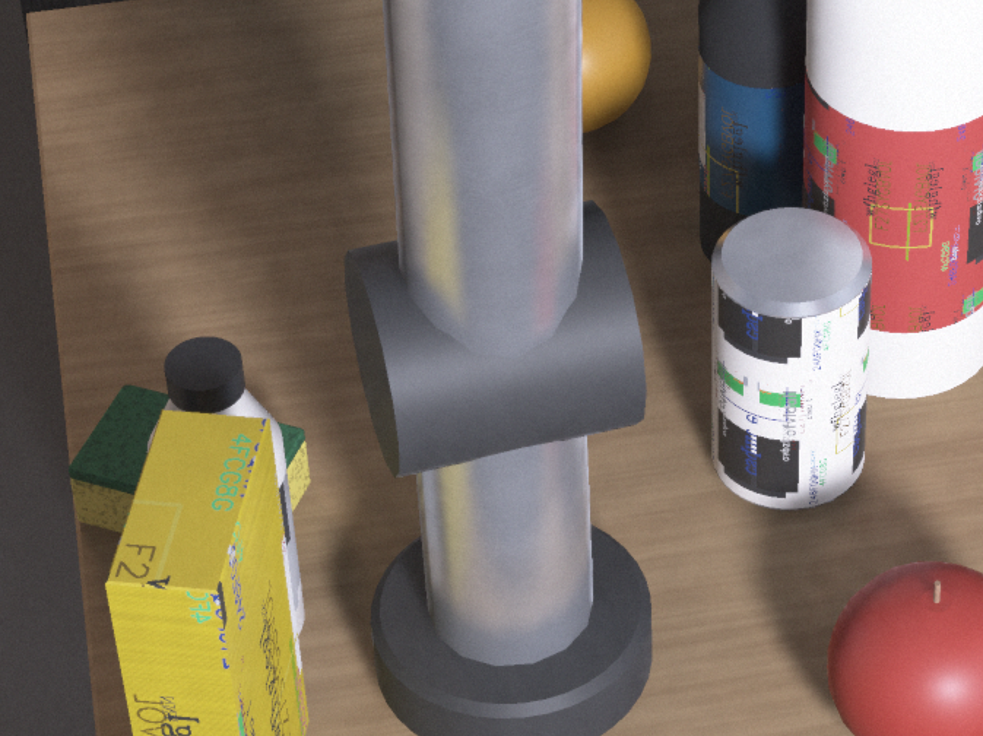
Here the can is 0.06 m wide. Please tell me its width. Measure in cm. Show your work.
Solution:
Actual size ~ 6.0 cm (as stated)
There's nothing to calculate: the width is 6.0 cm.
